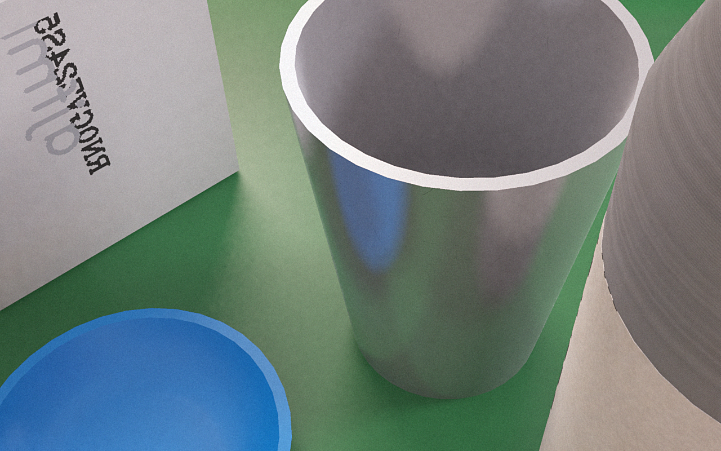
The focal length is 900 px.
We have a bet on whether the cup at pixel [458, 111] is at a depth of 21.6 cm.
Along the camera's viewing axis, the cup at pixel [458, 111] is 23.3 cm out.
